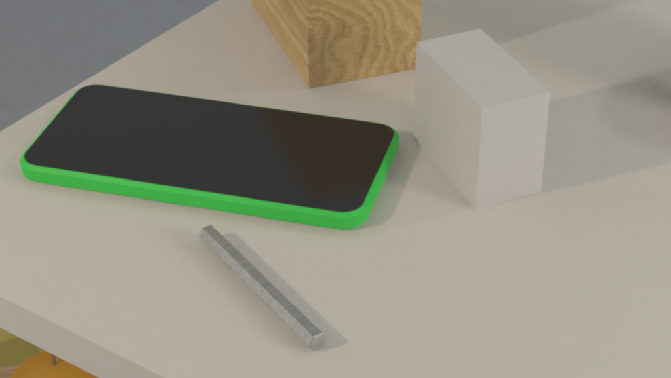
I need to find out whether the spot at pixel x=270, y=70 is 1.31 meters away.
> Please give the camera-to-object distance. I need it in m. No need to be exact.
Approx. 0.67 meters
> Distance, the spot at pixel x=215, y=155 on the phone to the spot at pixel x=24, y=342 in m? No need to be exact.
Approx. 0.46 meters
